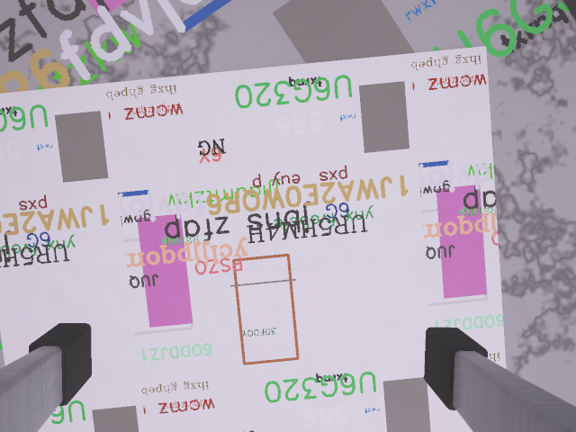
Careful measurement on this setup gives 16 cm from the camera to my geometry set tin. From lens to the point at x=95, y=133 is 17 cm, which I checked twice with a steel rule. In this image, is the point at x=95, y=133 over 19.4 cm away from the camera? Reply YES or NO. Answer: NO
